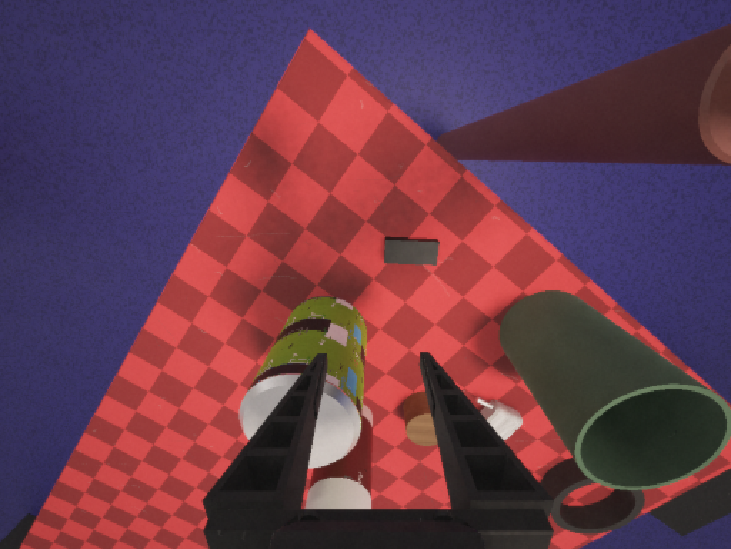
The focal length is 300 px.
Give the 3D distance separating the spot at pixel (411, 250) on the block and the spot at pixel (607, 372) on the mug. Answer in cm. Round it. 14cm
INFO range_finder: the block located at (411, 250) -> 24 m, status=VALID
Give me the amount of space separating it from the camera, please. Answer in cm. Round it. It looks closer to 24cm, so I'd double-check that 24 m.
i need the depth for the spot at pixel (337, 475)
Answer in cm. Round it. 23cm
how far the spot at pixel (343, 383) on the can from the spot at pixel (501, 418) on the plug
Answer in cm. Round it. 20cm
